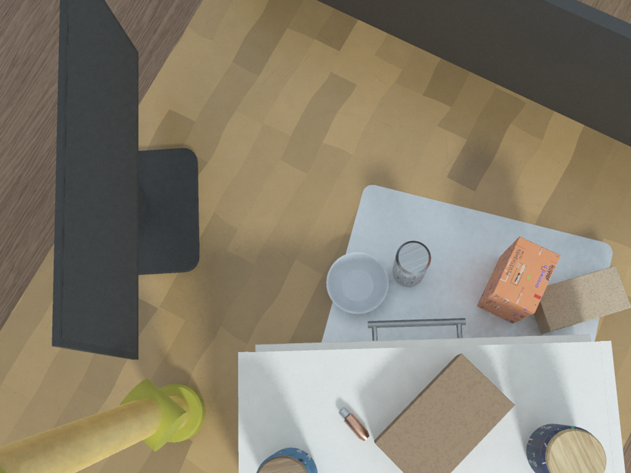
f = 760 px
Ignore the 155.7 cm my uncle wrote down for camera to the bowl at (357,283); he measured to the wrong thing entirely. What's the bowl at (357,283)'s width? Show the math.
Depth ≈ 124.5 cm
Opposite edges: (326, 283), (388, 283)
Apparent size = 388 - 326 = 62 px
True size = depth × apparent size / focal length = 124.5 × 62 / 760 = 10.2 cm
